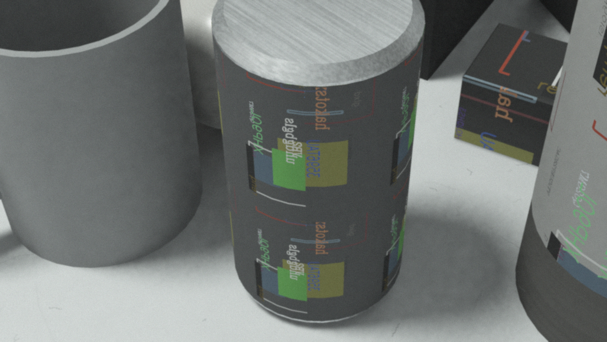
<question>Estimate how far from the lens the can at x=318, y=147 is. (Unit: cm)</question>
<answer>~27.9 centimetres</answer>
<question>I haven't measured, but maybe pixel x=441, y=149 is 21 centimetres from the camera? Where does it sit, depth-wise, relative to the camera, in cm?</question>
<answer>~41.4 centimetres</answer>
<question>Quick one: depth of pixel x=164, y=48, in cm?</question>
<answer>~32.1 centimetres</answer>
